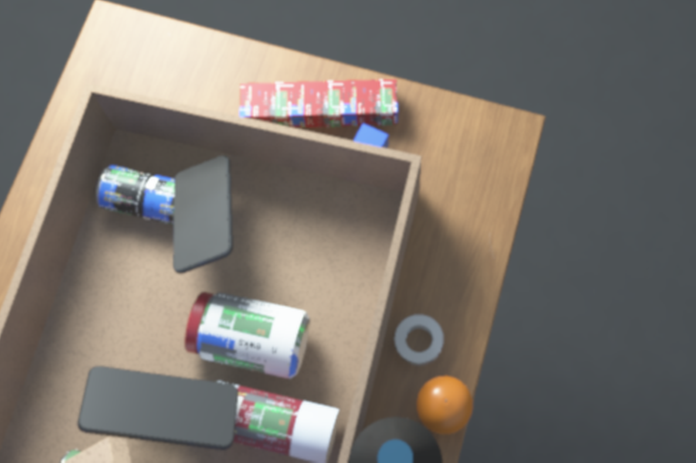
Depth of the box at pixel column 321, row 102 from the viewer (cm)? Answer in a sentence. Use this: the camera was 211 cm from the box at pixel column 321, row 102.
It's 211 cm away.
